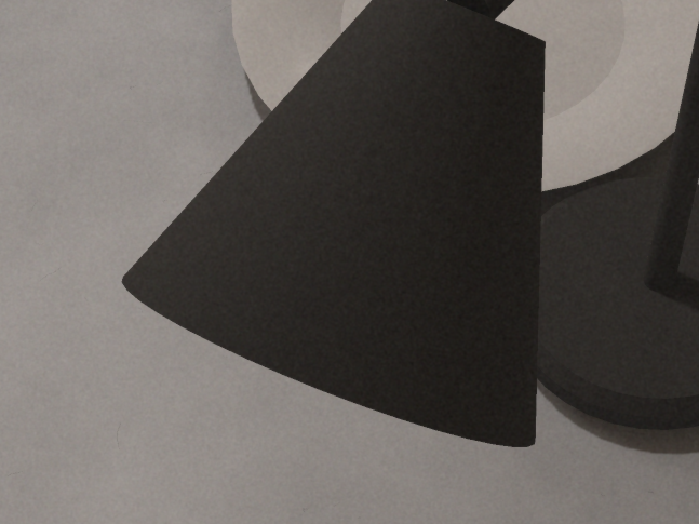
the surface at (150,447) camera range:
85.3 cm.
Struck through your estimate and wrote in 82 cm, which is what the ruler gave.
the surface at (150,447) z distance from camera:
82 cm.
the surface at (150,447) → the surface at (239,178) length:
31.3 cm.
